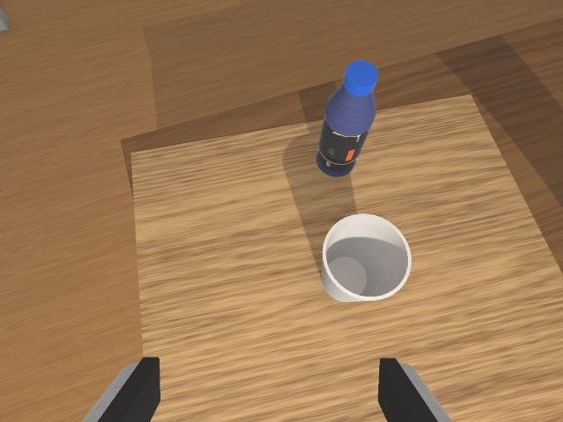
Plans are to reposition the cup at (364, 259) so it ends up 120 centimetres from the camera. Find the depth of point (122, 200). Approximately 112.3 centimetres
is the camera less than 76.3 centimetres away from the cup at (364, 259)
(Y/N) Y
